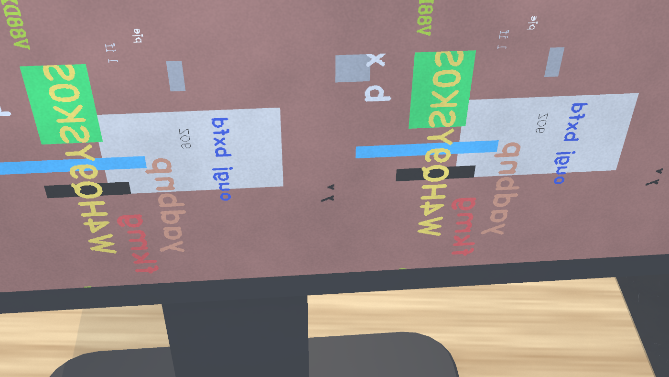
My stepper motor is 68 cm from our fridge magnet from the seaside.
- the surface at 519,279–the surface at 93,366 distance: 24 cm.
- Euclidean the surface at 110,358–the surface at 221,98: 24 cm.
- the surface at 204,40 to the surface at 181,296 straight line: 10 cm.
